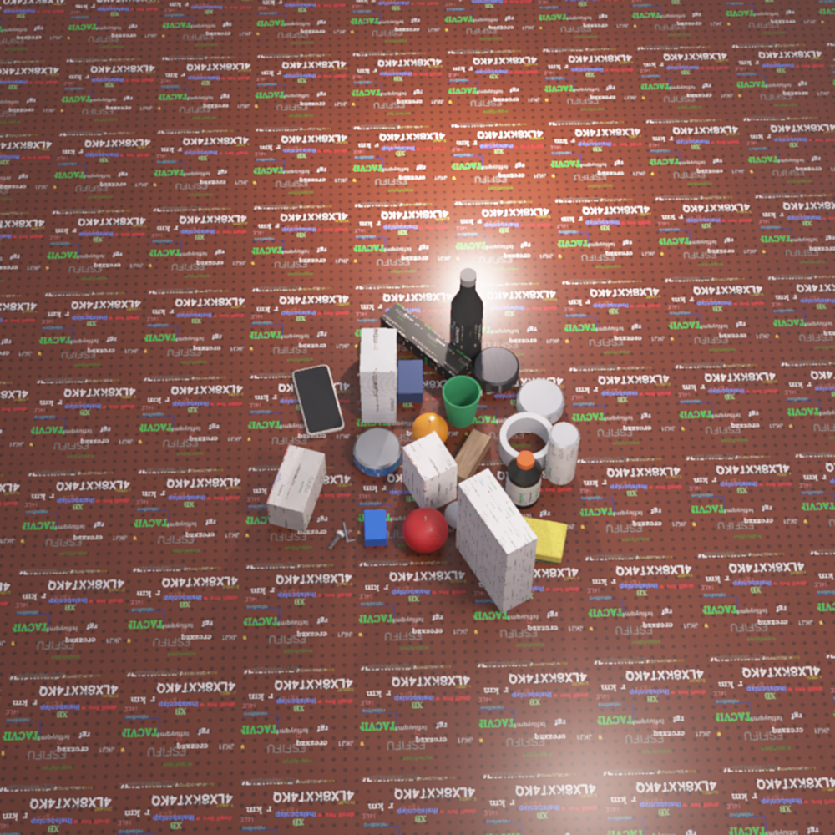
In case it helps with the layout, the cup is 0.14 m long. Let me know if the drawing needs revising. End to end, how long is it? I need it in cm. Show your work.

Real span: about 14.0 cm (from the question)
There's nothing to calculate: the length is 14.0 cm.
